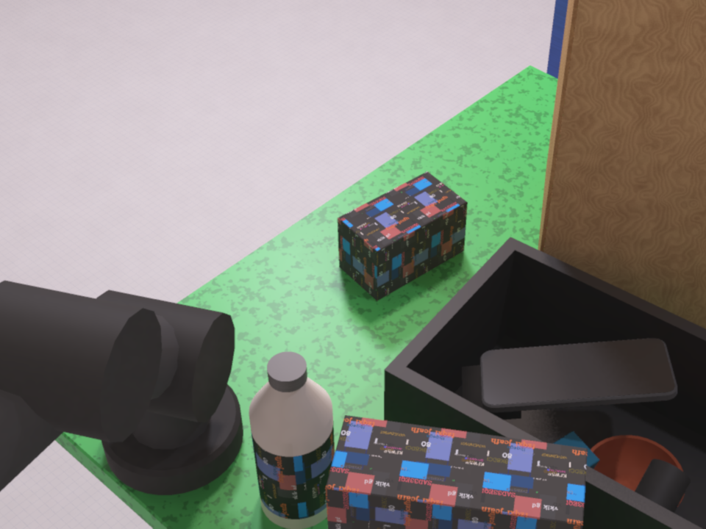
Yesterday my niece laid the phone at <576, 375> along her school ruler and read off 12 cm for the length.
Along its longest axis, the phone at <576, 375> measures 12 cm.
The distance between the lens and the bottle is 64 cm.
